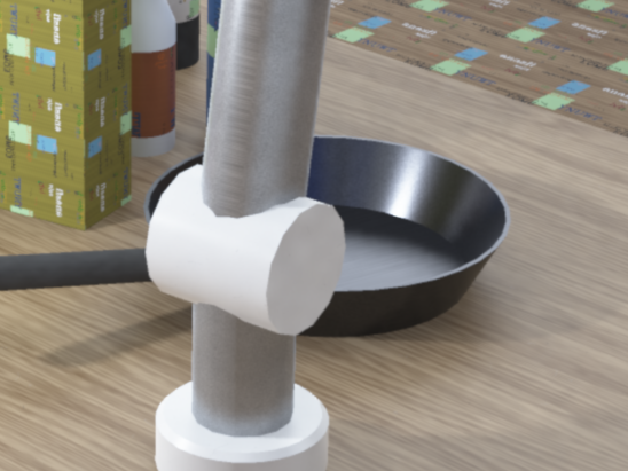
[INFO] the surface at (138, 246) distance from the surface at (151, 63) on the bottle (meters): 0.17
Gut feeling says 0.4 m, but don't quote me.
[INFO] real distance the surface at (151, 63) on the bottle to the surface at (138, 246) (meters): 0.17
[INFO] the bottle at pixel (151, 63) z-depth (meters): 1.77
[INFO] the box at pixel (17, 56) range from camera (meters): 1.65
